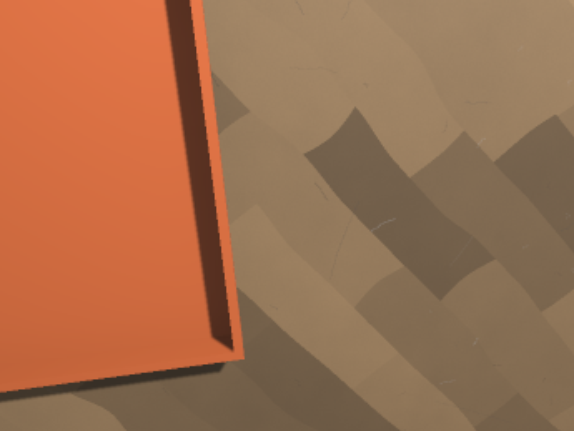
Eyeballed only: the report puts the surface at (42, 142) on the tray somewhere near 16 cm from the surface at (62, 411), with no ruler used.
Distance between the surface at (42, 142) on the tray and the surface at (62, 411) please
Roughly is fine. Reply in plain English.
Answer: About 11 cm, straight-line.
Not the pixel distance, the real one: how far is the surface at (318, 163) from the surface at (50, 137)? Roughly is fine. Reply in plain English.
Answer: approx 9 cm
